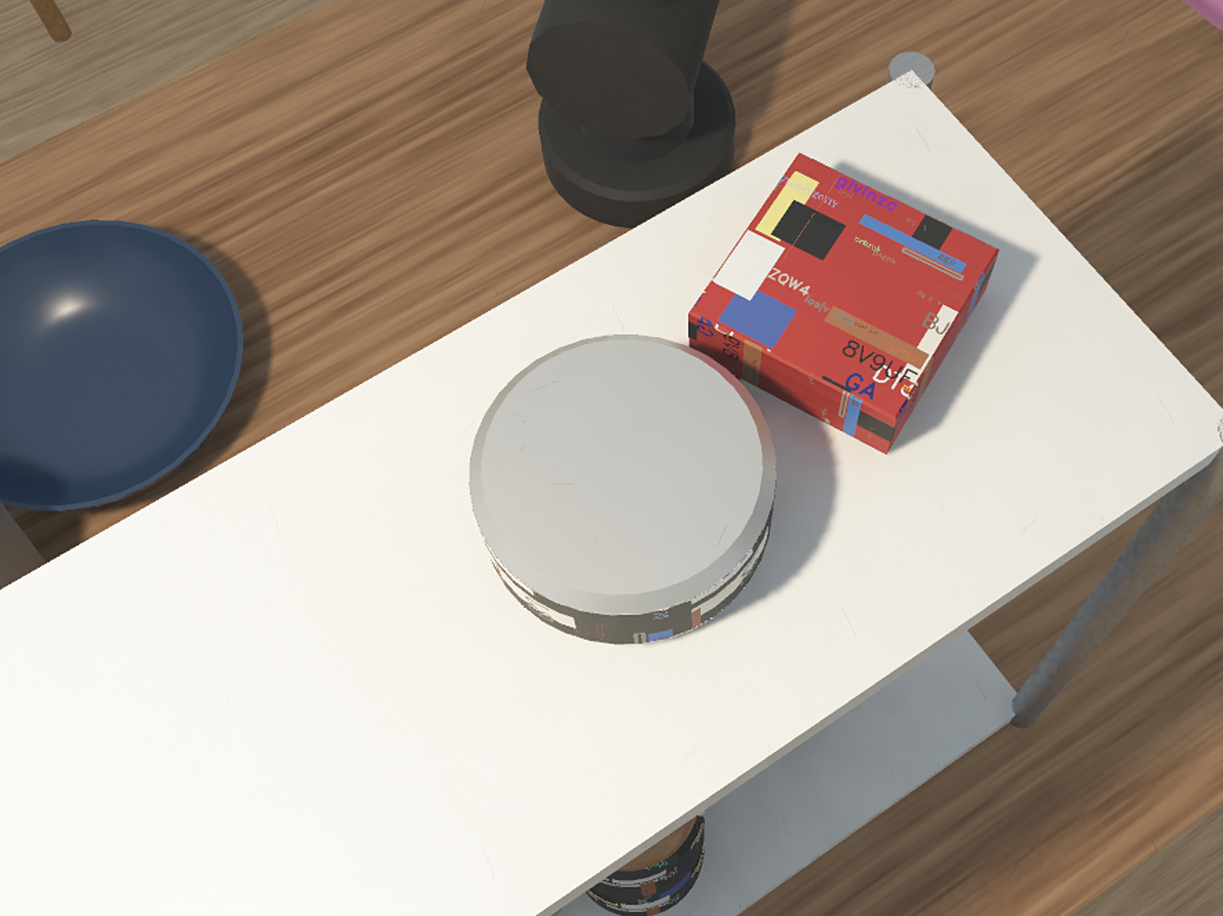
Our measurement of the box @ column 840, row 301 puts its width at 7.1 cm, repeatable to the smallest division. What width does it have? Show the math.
Physical span ≈ 7.1 cm, as given
No estimate is needed, so the answer is 7.1 cm.
